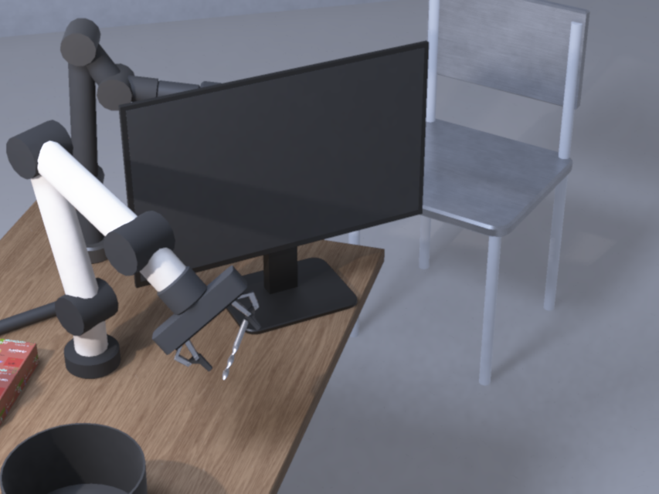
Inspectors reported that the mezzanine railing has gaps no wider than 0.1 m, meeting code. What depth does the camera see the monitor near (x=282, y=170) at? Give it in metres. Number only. 2.35
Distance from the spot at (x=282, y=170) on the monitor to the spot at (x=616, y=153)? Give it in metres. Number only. 2.36
